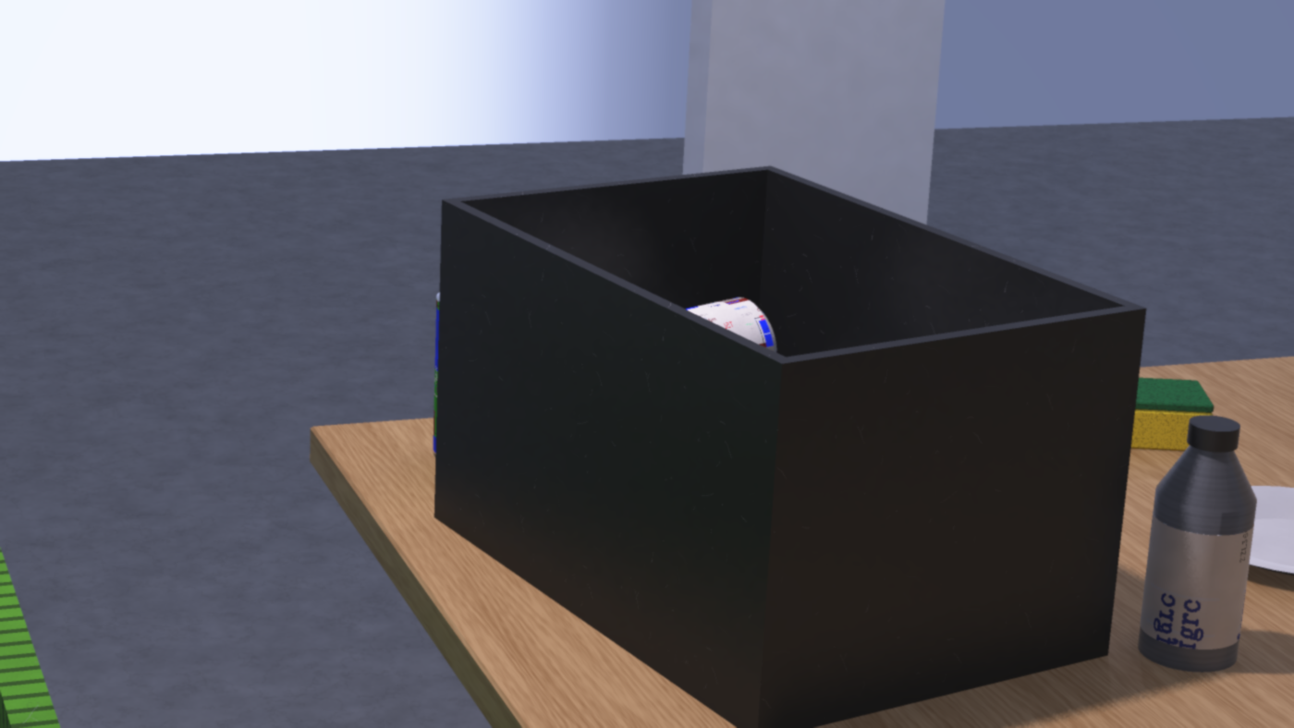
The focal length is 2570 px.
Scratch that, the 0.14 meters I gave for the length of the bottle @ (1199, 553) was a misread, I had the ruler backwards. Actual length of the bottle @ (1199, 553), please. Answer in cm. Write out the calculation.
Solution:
Depth: about 153.4 cm
Endpoints: (1184, 670), (1216, 416)
Apparent size = sqrt((1216 - 1184)^2 + (670 - 416)^2) = 256 px
Physical size = depth * apparent size / focal length = 153.4 * 256 / 2570 = 15.3 cm
